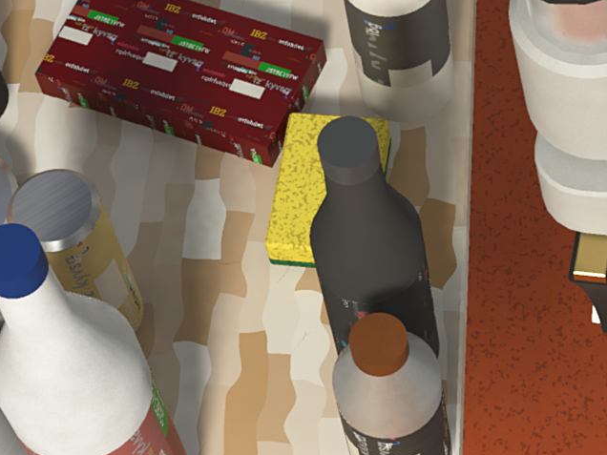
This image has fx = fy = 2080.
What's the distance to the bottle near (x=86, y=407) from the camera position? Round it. Around 101cm.
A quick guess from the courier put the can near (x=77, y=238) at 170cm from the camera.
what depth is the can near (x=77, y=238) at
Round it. Around 113cm.
